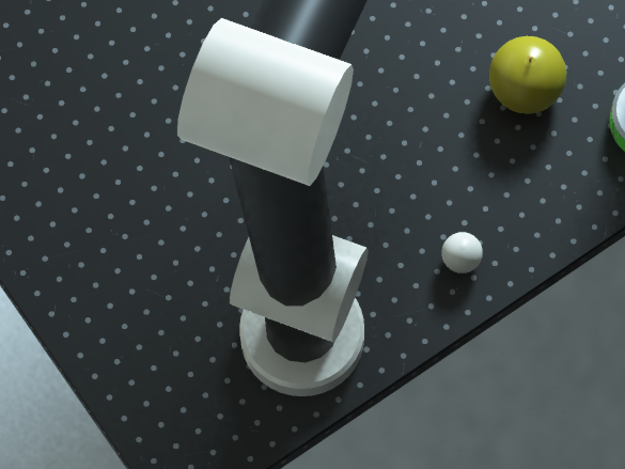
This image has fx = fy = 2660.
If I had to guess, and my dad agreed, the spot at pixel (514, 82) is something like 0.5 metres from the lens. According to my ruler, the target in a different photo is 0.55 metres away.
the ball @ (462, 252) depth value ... 2.6 metres
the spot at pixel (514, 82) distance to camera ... 2.6 metres
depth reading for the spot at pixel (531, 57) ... 2.6 metres
